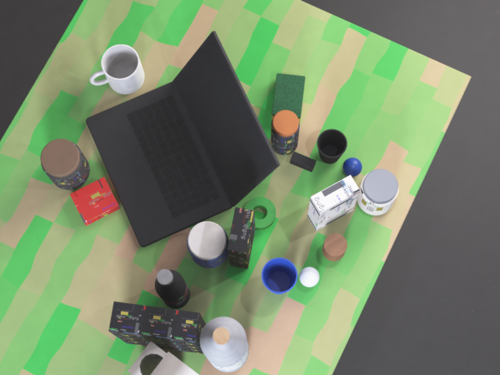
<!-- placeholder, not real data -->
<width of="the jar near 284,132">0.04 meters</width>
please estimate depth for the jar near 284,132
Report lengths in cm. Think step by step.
Actual size ≈ 5.8 cm
Endpoints: (271, 132), (299, 133)
Size in pixels = √((299 − 271)² + (133 − 132)²) = 28 px
Focal length ≈ 930 px
Distance from the camera = focal length × actual size ÷ size in pixels = 930 × 5.8 ÷ 28 = 192.6 cm
